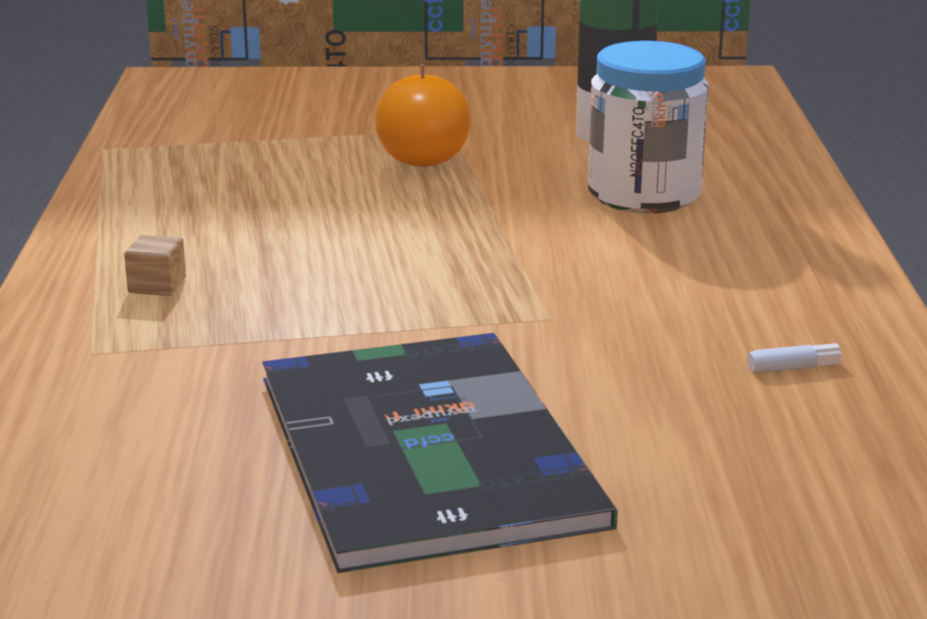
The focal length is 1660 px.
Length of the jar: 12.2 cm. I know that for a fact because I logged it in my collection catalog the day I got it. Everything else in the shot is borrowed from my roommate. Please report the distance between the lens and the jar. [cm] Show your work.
Actual span = 12.2 cm (given)
Edges: (645, 213), (651, 41)
Span in pixels = √((651 − 645)² + (213 − 41)²) = 172 px
Depth = focal length × actual span ÷ span in pixels = 1660 × 12.2 ÷ 172 = 117.7 cm
